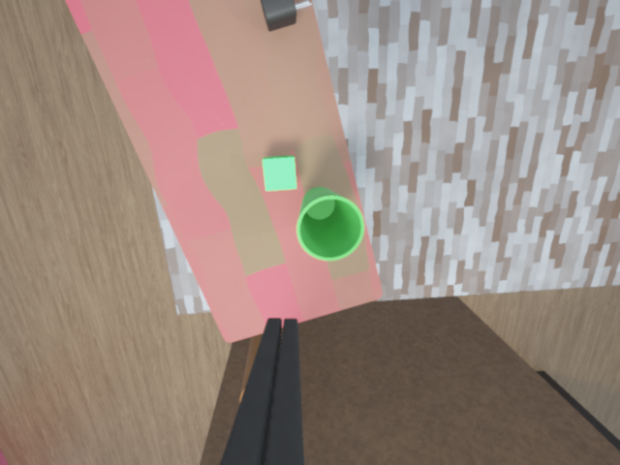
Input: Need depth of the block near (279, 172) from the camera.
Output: The depth is 35.5cm.
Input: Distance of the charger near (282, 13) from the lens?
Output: The charger near (282, 13) sits about 30.6cm away.
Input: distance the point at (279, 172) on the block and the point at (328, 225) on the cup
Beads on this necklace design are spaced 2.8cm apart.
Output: approx 9.1cm
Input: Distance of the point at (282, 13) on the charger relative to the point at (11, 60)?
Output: Just about 141.1cm.
